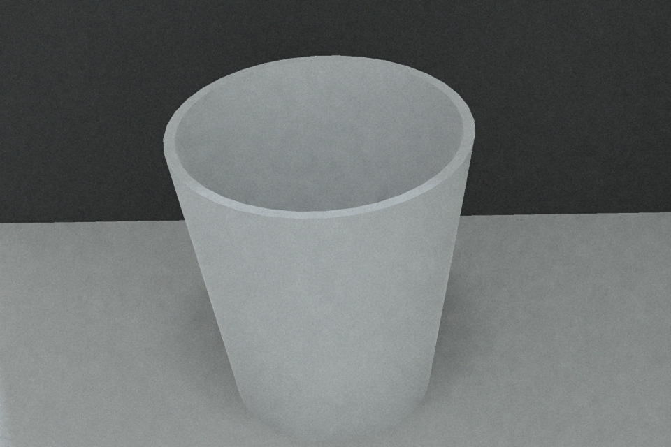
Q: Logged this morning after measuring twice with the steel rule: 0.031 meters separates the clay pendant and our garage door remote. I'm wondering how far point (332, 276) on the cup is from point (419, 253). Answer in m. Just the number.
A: 0.025
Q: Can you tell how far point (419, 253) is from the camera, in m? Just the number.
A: 0.355
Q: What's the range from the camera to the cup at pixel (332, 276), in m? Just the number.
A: 0.347
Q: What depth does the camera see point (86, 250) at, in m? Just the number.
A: 0.476
